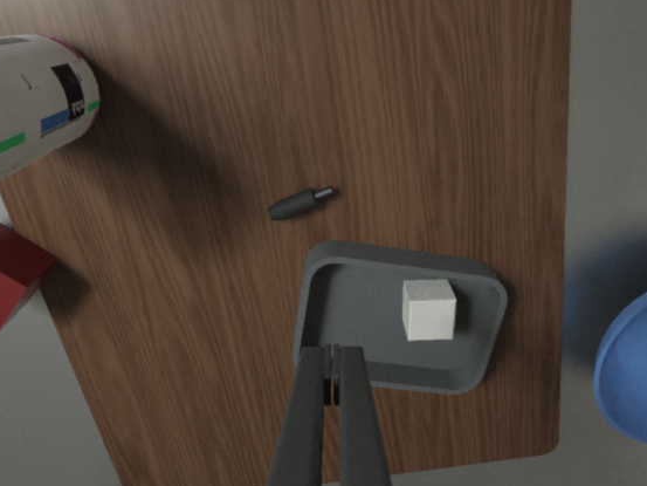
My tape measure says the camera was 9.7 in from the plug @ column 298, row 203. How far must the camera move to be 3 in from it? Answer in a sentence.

That would be 6.7 in.

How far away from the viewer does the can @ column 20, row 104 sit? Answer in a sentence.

The camera is 6.8 in from the can @ column 20, row 104.

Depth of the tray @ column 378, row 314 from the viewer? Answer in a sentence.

The depth is 11 in.

